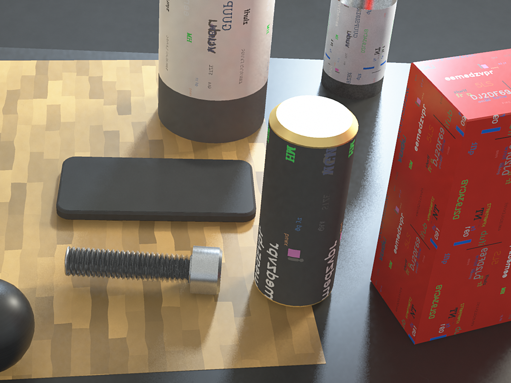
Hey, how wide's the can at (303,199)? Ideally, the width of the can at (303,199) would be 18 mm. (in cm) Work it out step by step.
Depth ≈ 61.8 cm
Opposite edges: (261, 195), (345, 207)
Size in the image = √((345 − 261)² + (207 − 195)²) = 85 px
Focal length ≈ 1010 px
True size = depth × size in the image / focal length = 61.8 × 85 / 1010 = 5.2 cm
